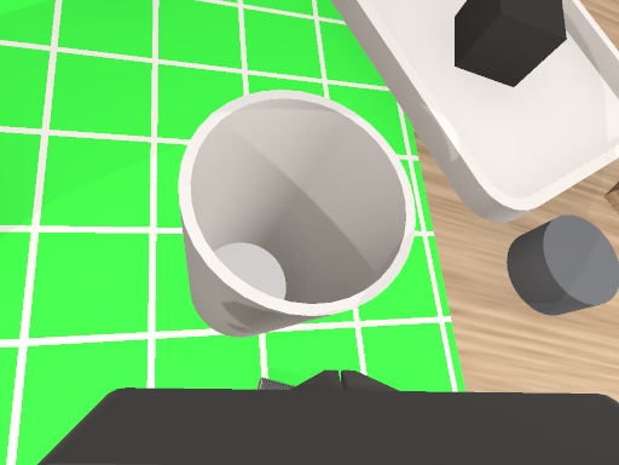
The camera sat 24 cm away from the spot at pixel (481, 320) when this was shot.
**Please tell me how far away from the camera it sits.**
24 cm

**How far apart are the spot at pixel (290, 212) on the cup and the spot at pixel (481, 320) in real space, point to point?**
about 12.4 cm

